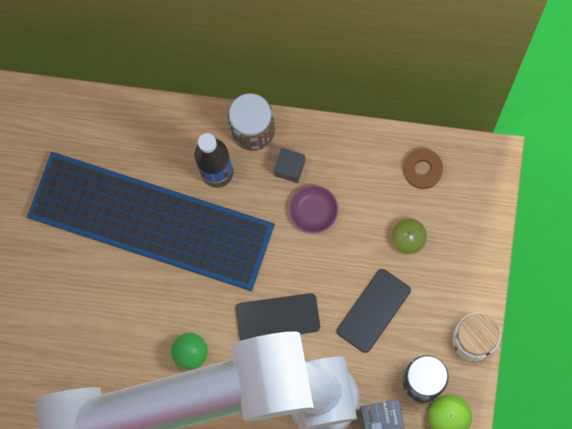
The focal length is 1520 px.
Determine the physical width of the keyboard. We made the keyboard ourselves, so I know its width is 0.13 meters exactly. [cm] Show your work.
Real size = 13.0 cm (your figure)
Answer: 13.0 cm
